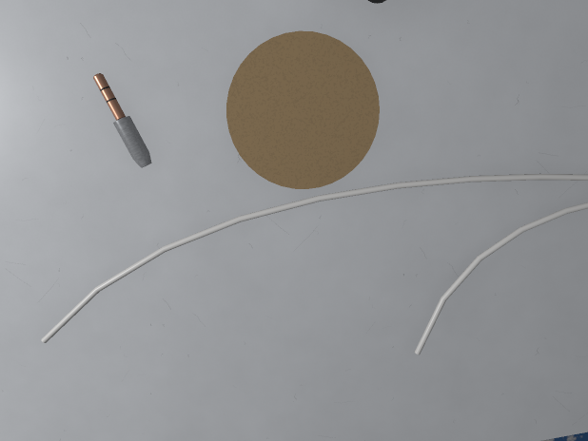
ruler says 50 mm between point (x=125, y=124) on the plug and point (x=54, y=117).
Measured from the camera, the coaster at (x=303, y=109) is 270 mm away.
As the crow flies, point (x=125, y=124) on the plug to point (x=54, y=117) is 50 mm.
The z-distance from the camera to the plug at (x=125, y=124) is 264 mm.
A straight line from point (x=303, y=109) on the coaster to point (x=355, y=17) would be 64 mm long.
